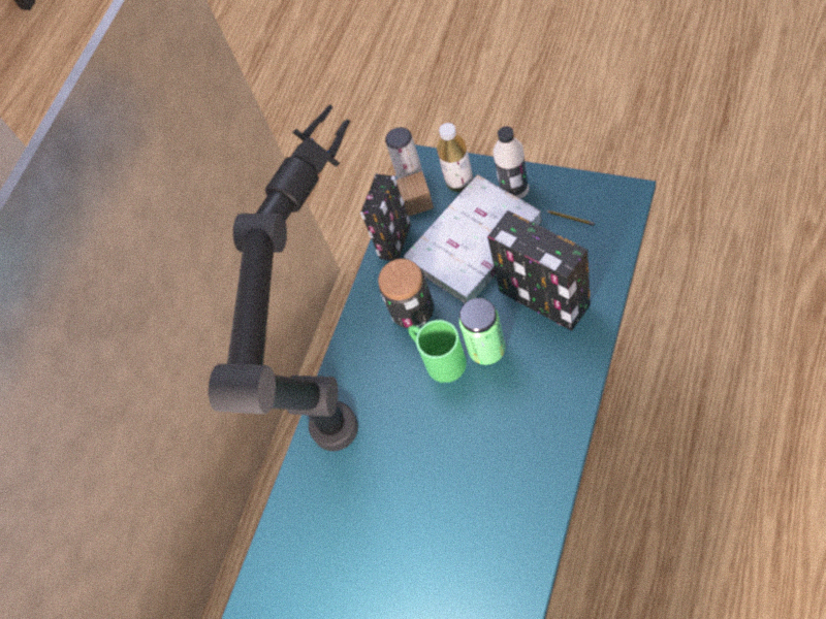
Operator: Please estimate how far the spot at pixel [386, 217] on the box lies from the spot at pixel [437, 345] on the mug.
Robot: 25 cm.
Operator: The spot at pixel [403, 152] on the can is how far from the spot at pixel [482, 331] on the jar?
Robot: 43 cm.
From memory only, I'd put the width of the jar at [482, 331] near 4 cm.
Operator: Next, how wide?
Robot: 6 cm.
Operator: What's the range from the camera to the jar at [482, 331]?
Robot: 162 cm.
